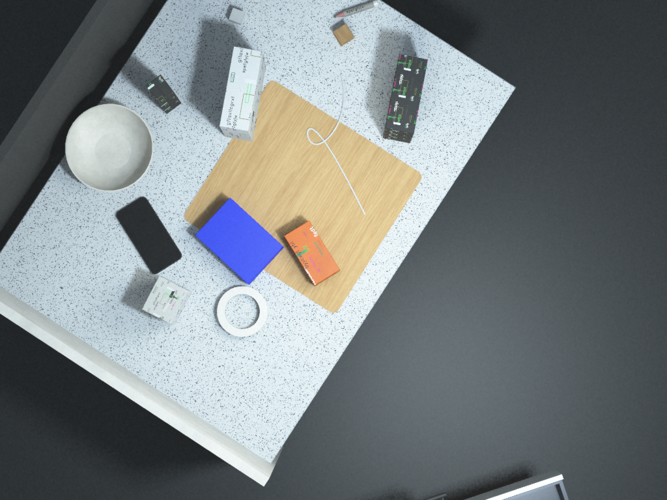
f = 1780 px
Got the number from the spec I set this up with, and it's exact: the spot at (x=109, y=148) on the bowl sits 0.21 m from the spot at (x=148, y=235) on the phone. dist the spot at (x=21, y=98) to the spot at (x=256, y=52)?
About 1.08 m

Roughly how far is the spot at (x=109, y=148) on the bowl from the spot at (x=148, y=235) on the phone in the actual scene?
0.21 m

